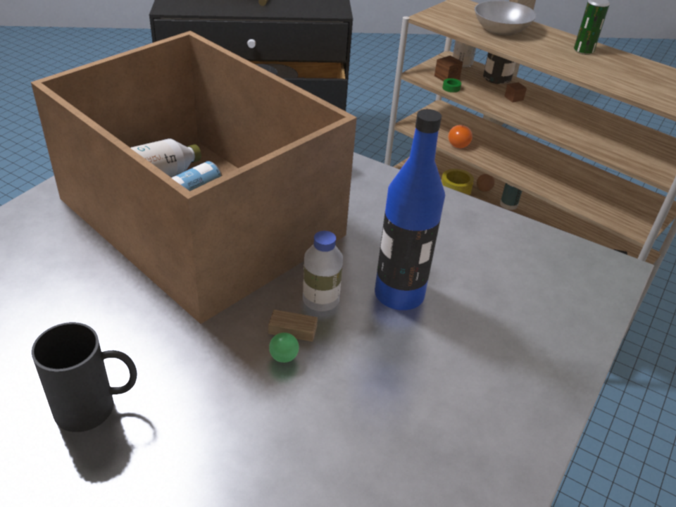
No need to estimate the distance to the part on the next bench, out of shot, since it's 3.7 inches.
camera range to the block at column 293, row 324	37.3 inches
